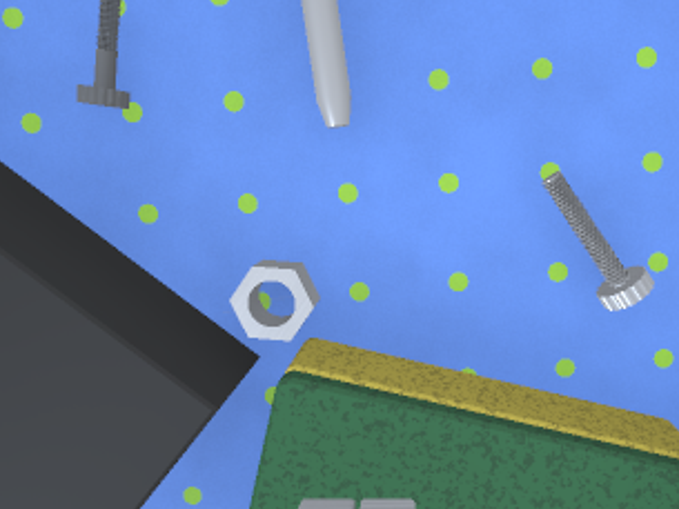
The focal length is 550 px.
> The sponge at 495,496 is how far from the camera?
It's about 127 mm away.
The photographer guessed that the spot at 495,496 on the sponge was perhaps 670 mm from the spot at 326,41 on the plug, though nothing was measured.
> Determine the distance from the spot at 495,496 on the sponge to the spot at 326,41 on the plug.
approx 117 mm
